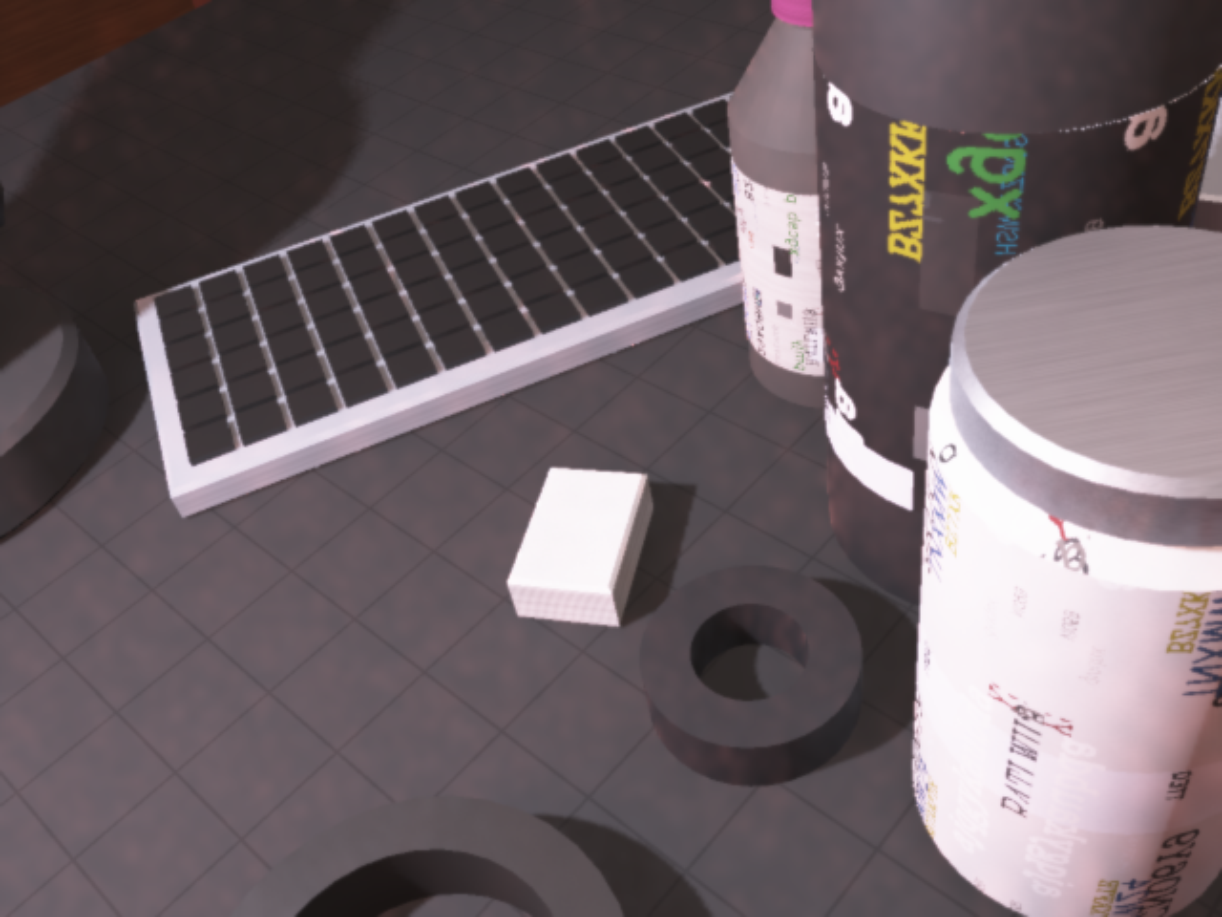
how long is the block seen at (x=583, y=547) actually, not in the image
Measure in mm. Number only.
50
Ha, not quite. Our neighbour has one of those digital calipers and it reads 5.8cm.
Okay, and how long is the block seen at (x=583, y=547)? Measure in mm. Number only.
58
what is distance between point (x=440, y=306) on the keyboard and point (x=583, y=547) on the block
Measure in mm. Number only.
170
